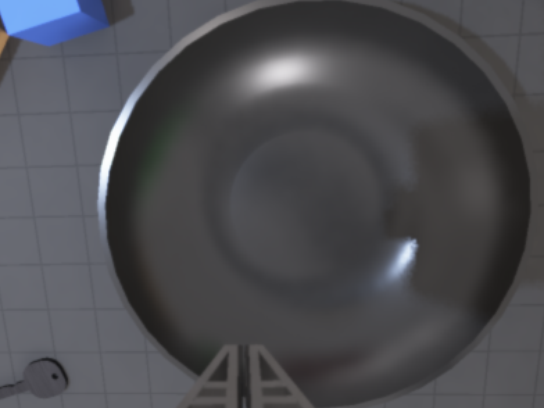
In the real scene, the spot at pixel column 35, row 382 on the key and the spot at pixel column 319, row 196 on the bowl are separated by 193 millimeters, point to point.
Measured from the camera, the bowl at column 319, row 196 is 206 millimeters away.
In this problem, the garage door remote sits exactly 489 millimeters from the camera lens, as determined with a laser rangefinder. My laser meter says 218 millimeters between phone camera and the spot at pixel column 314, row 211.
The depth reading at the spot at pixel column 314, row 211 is 218 millimeters.
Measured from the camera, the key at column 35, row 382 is 241 millimeters away.
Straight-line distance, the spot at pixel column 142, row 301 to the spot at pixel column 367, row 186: 125 millimeters.
